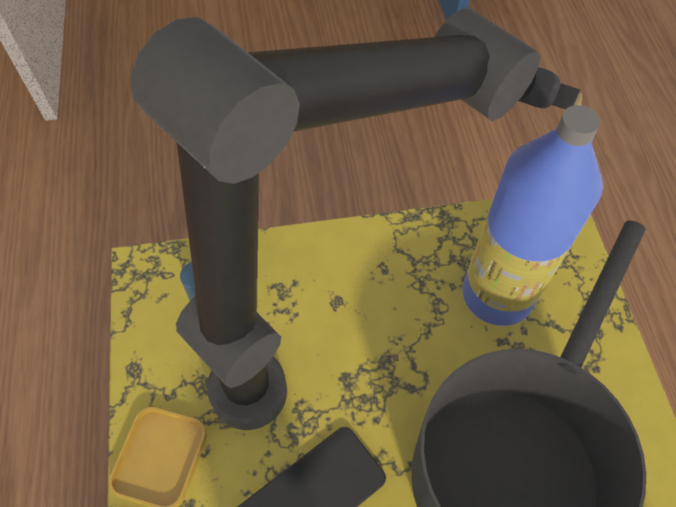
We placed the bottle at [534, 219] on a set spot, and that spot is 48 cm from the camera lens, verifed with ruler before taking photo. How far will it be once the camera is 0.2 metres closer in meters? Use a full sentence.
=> That would be 0.28 metres.
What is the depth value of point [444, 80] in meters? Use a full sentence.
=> Point [444, 80] sits 0.39 metres from the camera.
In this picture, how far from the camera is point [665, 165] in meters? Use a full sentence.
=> In camera coordinates, point [665, 165] has a depth of 1.462 metres.
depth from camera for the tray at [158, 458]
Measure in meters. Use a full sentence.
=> The z-distance from the camera to the tray at [158, 458] is 0.569 metres.
